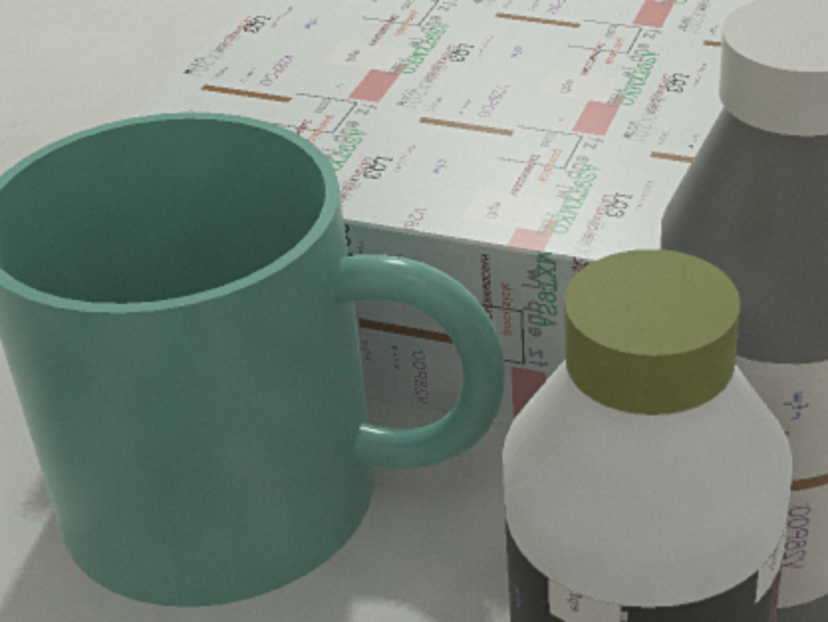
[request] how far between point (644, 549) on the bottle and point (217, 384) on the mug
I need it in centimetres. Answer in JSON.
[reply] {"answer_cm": 11.1}
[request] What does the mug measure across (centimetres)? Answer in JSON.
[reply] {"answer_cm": 9.8}
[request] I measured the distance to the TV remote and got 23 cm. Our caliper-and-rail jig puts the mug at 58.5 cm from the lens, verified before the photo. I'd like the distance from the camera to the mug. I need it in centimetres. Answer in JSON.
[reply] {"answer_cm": 58.5}
